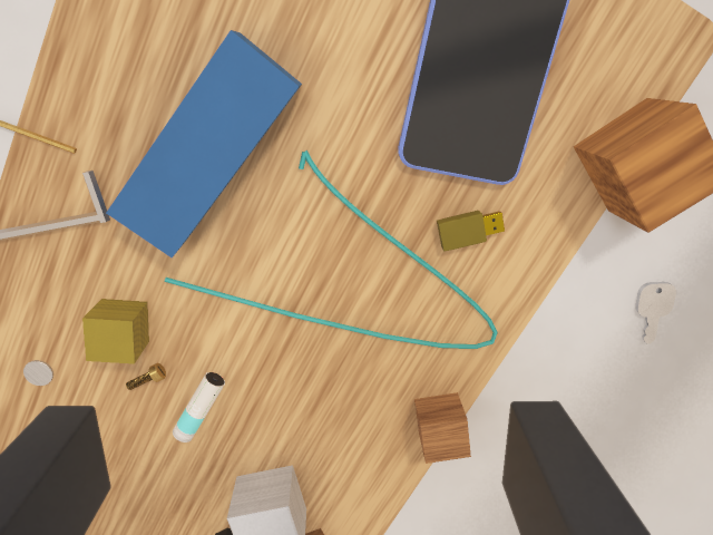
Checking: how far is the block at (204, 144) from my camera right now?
11.3 inches
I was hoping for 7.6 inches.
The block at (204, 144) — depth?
11.3 inches
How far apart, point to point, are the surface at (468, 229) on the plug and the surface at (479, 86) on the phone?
3.2 inches
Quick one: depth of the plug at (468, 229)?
13 inches
